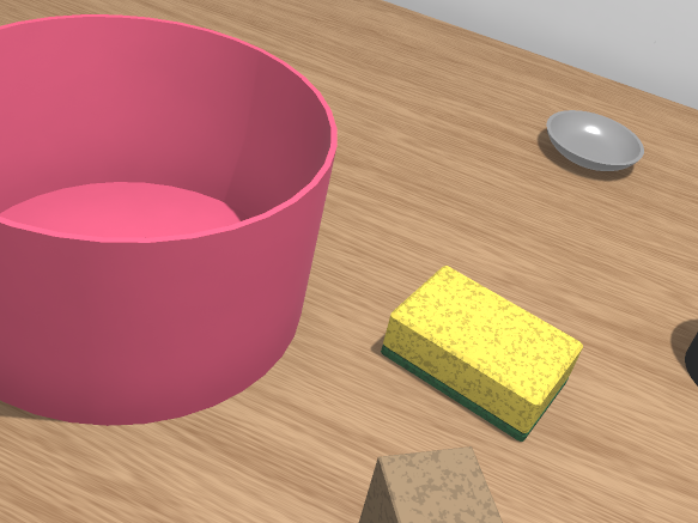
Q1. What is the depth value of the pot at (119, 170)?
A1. Depth: 541 mm.

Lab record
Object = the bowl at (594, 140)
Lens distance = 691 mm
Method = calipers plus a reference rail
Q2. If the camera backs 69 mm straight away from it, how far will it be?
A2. That comes to 760 mm.

